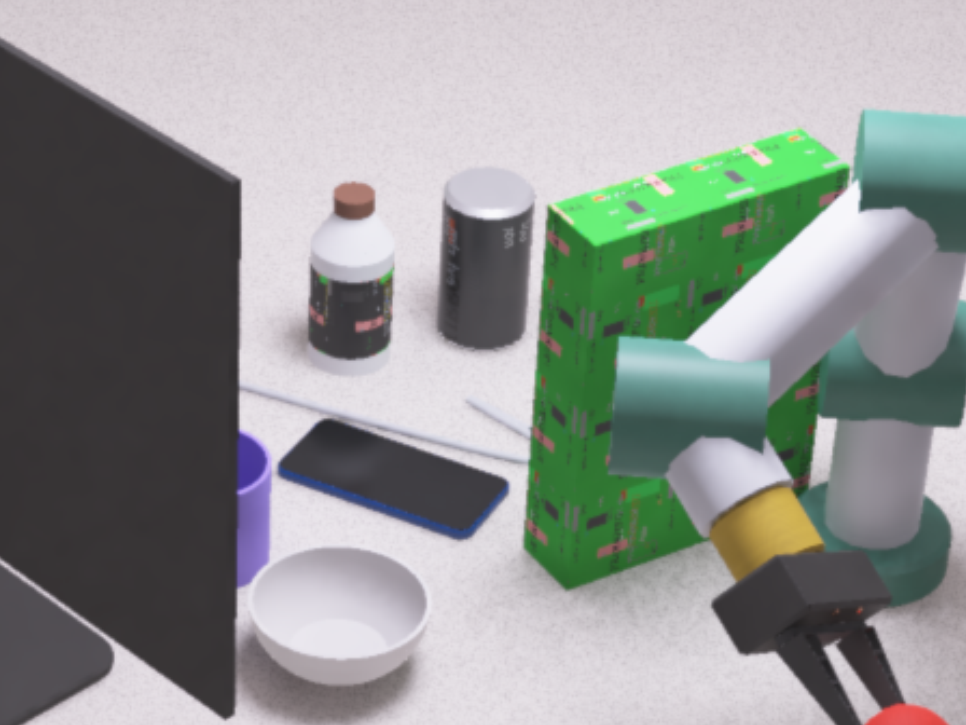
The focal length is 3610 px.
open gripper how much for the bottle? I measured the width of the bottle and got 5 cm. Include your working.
True size = 5.0 cm (given)
Answer: 5.0 cm
